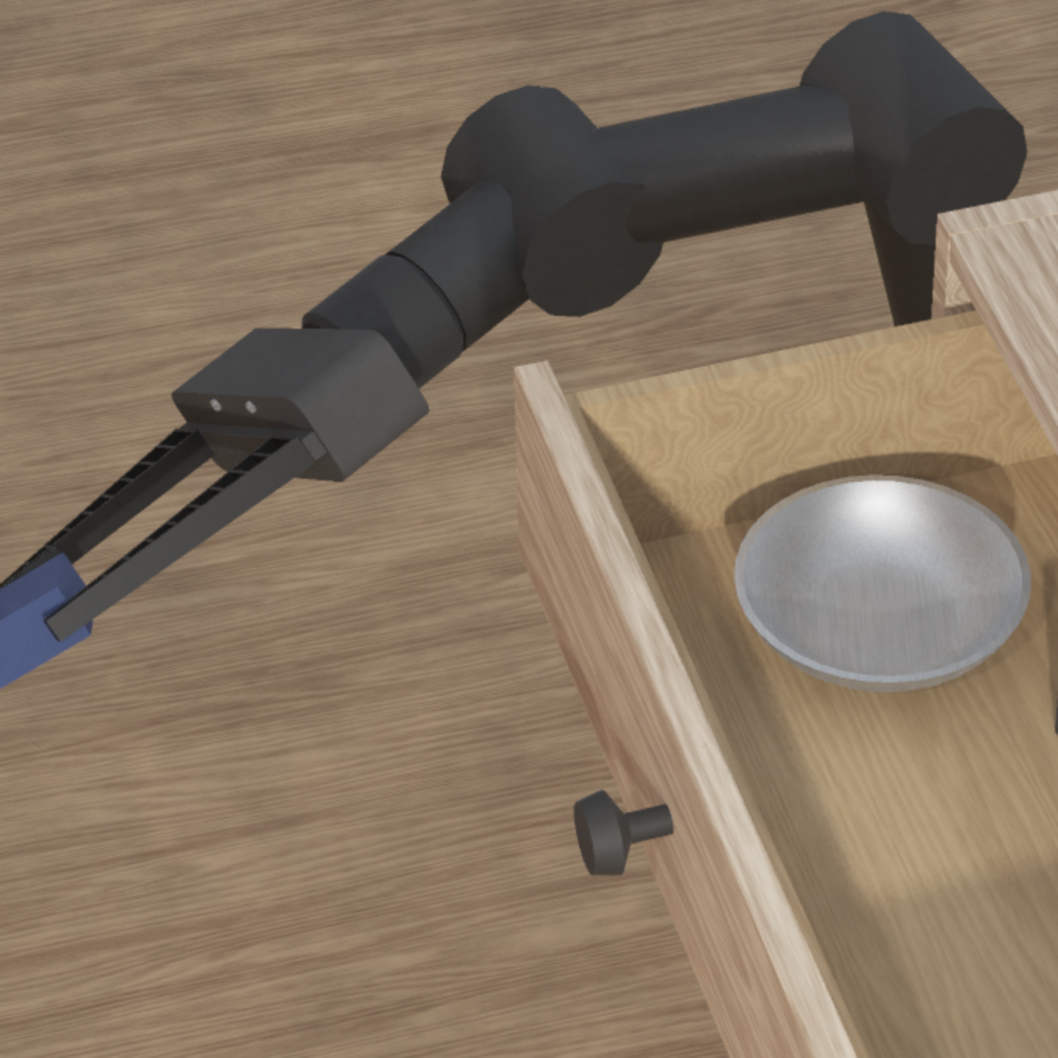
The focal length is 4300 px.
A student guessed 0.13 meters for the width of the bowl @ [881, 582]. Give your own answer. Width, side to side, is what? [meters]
0.1 meters.
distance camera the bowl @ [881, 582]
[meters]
1.5 meters.
